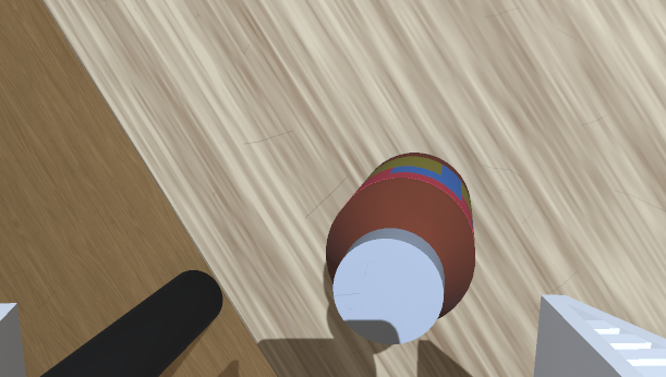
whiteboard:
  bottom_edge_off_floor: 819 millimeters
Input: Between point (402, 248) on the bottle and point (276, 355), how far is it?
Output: 167 millimeters.
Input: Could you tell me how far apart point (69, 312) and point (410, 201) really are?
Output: 1054 millimeters.
